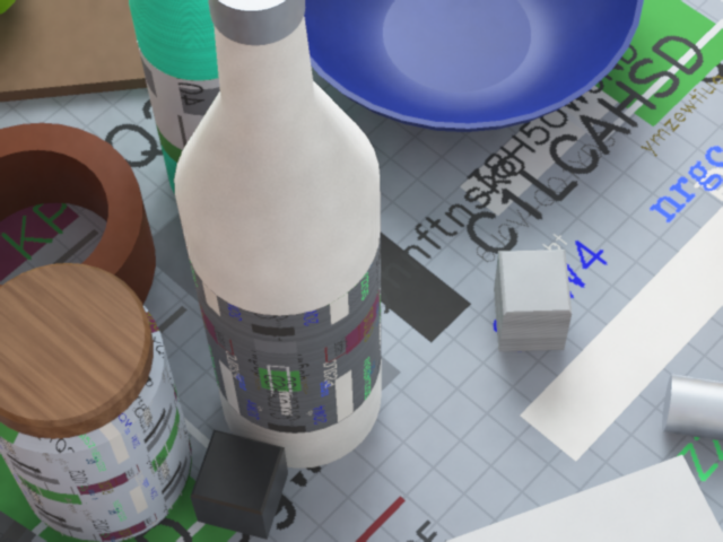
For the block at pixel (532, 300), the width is 1.4 inches.
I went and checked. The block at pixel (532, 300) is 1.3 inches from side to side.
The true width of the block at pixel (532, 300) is 1.3 inches.
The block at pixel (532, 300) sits 25.2 inches from the camera.
